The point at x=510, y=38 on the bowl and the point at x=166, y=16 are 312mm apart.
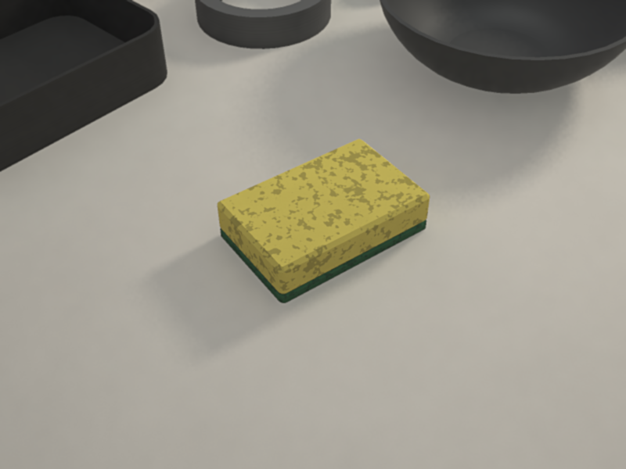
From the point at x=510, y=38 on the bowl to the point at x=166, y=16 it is 312mm.
